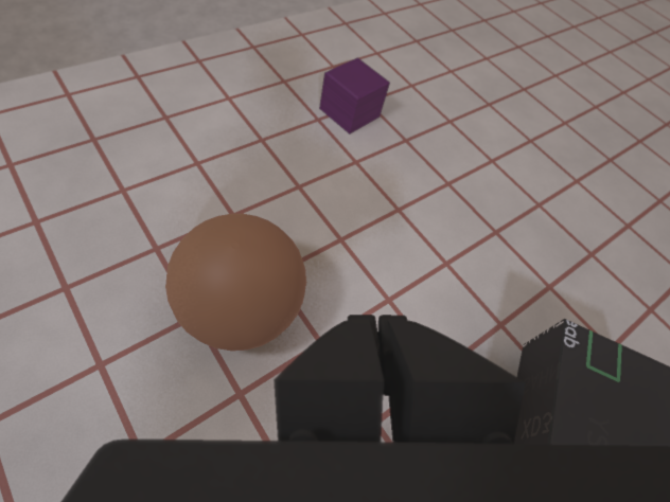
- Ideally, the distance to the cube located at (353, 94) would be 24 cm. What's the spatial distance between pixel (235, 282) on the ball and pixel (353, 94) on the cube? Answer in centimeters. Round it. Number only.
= 18
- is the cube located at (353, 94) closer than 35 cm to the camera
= Yes
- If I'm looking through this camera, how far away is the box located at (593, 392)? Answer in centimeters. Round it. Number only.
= 19
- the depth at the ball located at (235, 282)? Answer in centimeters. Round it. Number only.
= 17
